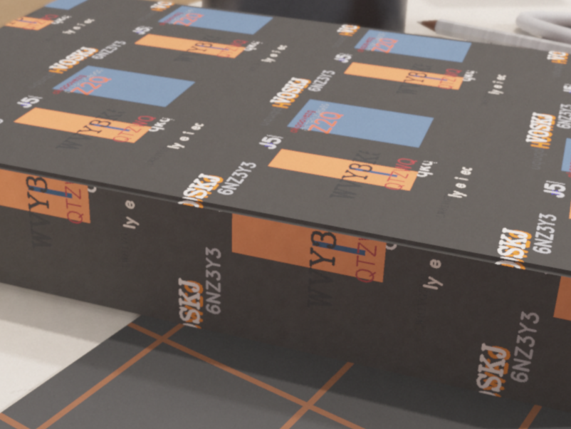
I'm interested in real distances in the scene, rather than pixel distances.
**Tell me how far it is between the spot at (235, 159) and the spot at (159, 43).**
8.9 cm

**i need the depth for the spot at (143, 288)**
22.1 cm

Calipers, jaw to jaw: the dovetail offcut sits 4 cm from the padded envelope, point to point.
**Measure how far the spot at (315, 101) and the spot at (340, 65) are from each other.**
3.1 cm

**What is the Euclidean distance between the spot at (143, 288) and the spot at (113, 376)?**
2.4 cm

